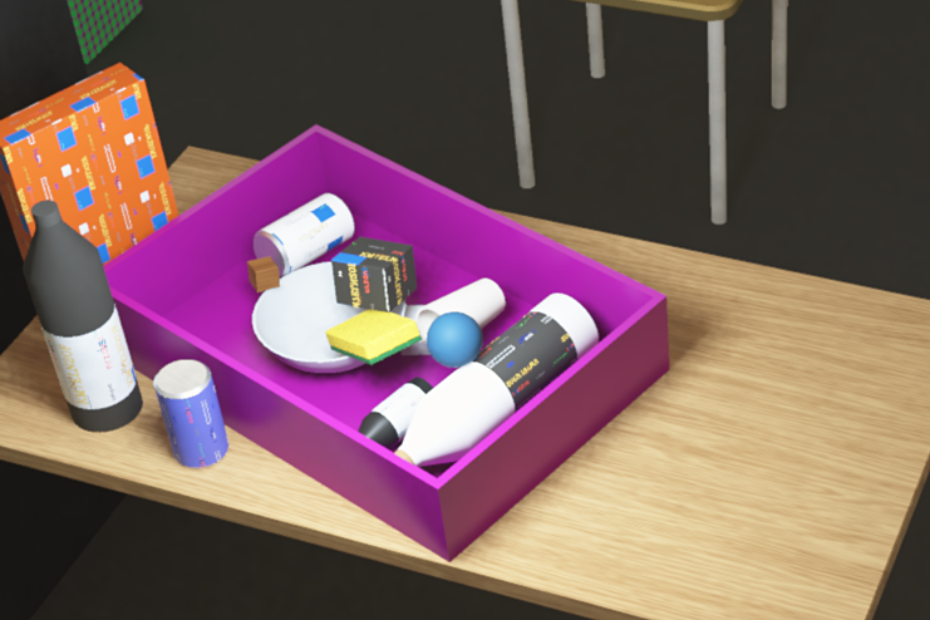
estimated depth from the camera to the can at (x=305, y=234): 8.2 ft
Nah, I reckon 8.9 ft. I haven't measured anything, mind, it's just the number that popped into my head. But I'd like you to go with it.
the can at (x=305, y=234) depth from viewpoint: 8.2 ft
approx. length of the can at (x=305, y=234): 0.4 ft
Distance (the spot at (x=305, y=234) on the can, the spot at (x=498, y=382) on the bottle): 1.2 ft
